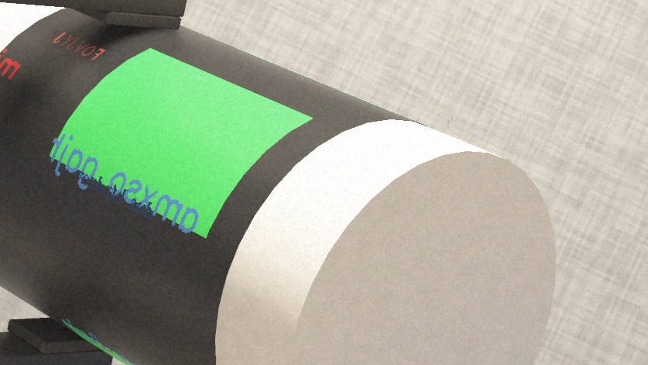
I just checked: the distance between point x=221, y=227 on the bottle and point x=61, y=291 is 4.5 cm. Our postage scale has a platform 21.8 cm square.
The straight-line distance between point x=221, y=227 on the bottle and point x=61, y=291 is 4.5 cm.
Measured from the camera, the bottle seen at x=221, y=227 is 29.9 cm away.
